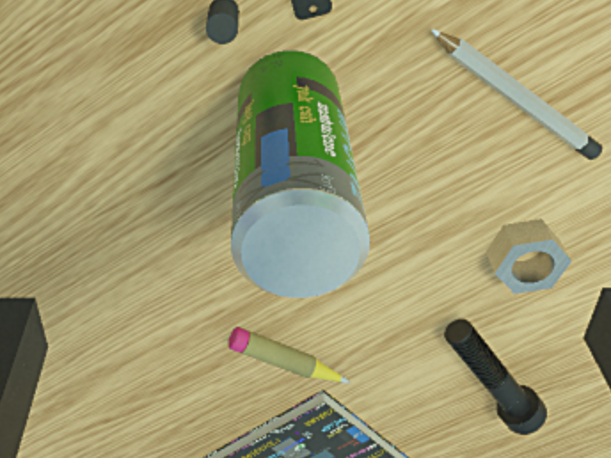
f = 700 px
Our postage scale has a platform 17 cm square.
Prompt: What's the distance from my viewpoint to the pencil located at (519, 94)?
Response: 37.1 cm

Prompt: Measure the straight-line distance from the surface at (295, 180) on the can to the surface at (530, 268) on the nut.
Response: 23.9 cm

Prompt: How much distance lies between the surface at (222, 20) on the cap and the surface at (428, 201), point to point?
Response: 16.9 cm

